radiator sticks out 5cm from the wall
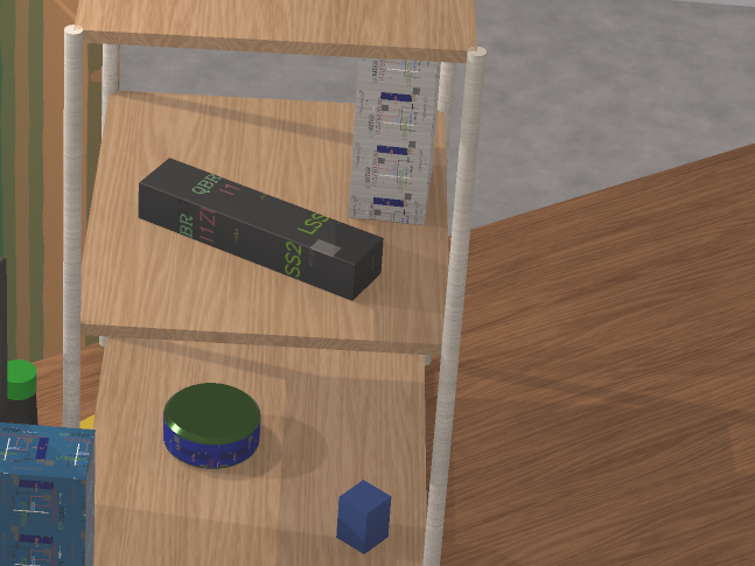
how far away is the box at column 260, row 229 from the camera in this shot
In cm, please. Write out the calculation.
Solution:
True size: about 21.1 cm
Endpoints: (139, 183), (379, 273)
Size in pixels = sqrt((379 - 139)^2 + (273 - 183)^2) = 256 px
Focal length: about 2890 px
Depth = focal length * true size / size in pixels = 2890 * 21.1 / 256 = 238.2 cm
